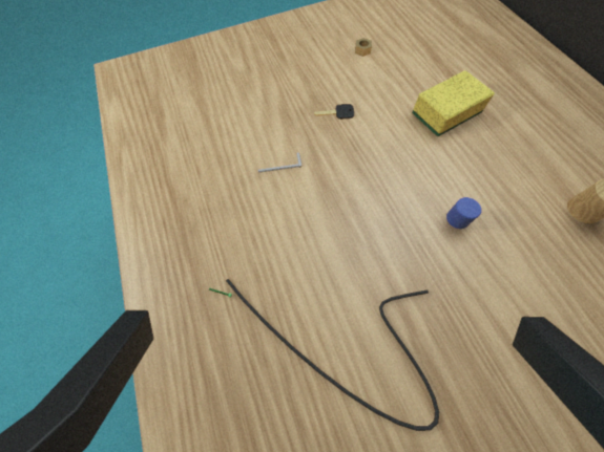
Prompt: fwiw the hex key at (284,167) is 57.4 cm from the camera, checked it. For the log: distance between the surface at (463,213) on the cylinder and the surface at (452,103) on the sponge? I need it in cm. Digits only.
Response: 22.9

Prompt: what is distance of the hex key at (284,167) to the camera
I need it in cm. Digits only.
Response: 57.4

